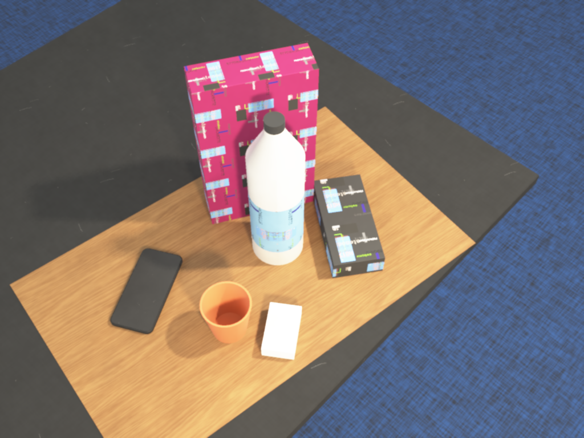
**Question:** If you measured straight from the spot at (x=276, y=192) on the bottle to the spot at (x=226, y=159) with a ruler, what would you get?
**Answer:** About 13 centimetres

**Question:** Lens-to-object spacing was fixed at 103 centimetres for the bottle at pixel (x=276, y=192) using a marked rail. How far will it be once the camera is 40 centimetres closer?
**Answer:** 63 centimetres

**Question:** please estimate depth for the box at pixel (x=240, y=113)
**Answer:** About 104.2 centimetres

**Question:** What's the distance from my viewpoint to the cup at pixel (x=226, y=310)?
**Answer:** About 113.3 centimetres

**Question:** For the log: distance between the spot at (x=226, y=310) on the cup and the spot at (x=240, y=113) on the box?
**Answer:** About 32 centimetres

